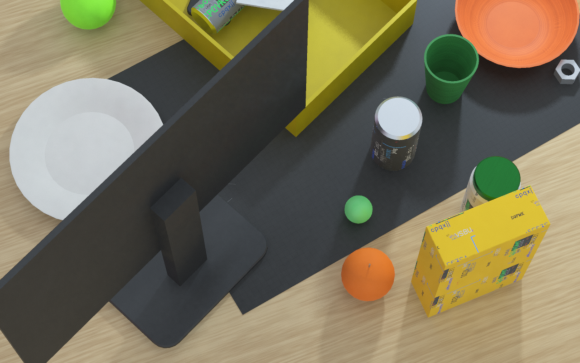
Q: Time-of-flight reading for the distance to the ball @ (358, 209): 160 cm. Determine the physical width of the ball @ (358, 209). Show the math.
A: Depth ≈ 160.0 cm (given)
Edges: (348, 219), (368, 199)
Apparent span = sqrt((368 - 348)^2 + (219 - 199)^2) = 28 px
Focal length ≈ 1390 px
True span = depth * apparent span / focal length = 160.0 * 28 / 1390 = 3.2 cm
